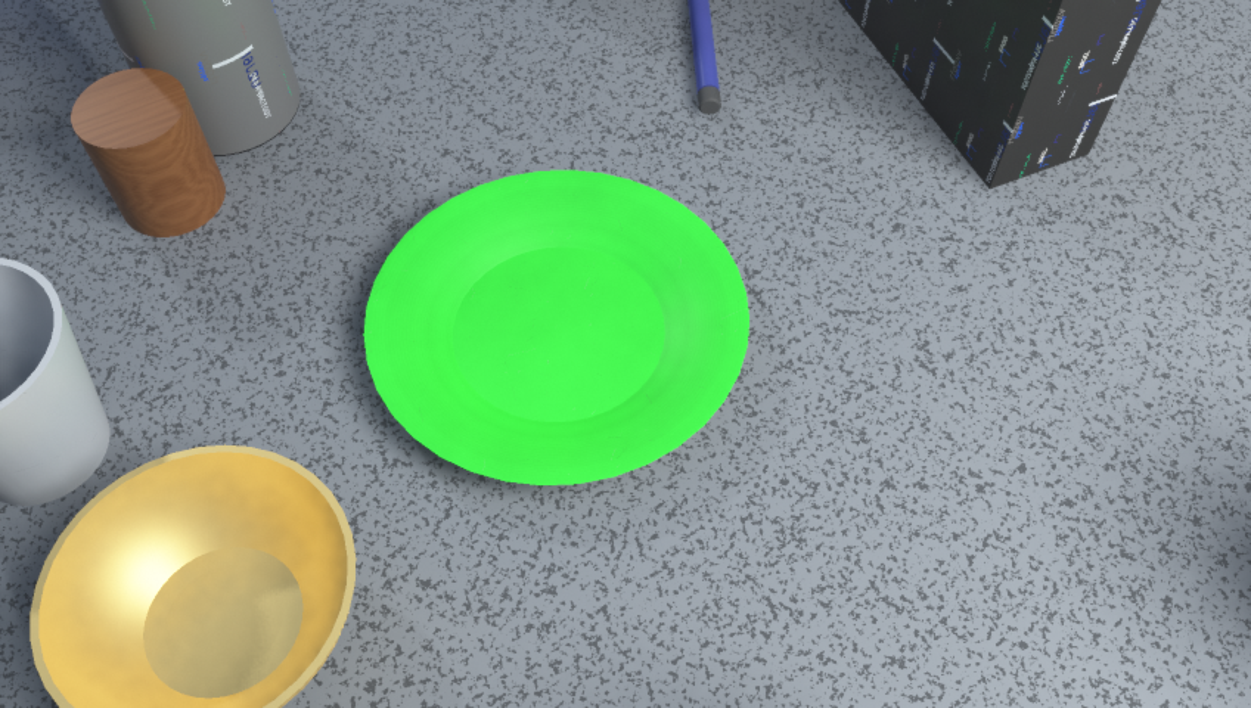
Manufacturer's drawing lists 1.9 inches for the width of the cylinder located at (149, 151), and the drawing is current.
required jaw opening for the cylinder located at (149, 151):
1.9 inches
